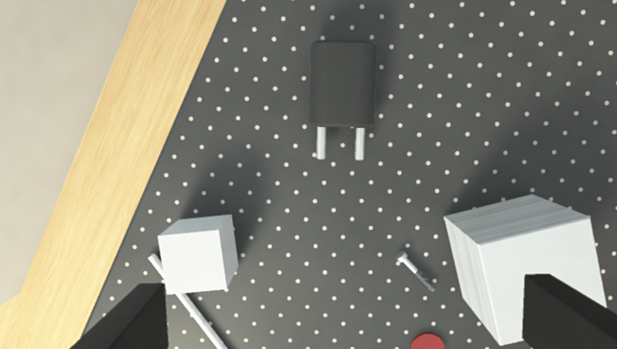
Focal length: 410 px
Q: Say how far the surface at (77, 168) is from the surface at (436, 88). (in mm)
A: 872 millimetres
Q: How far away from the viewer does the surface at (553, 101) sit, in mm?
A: 205 millimetres
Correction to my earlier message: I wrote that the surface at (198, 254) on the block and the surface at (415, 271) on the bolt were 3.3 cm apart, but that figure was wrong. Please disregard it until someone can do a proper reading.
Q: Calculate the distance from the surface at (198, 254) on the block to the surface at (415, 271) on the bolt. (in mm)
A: 111 millimetres
